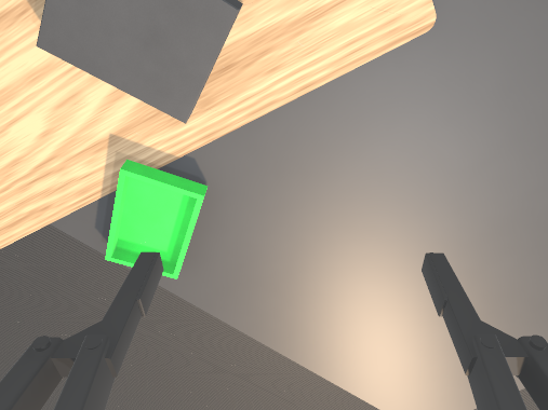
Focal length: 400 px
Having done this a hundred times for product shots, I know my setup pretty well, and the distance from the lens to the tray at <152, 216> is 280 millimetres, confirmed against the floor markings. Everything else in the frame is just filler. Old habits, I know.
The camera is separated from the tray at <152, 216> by 280 millimetres.
